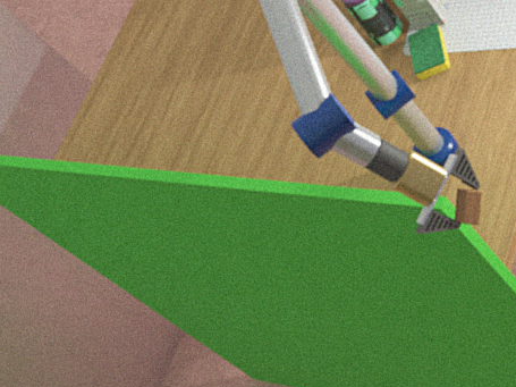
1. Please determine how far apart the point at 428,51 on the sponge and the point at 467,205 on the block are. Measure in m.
Looks like 0.67 meters.
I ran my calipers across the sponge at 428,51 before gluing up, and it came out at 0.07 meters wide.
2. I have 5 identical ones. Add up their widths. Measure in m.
That would be 0.35 meters.
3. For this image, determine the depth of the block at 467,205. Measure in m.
The depth is 1.63 meters.
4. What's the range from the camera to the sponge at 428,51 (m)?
Depth: 2.29 meters.
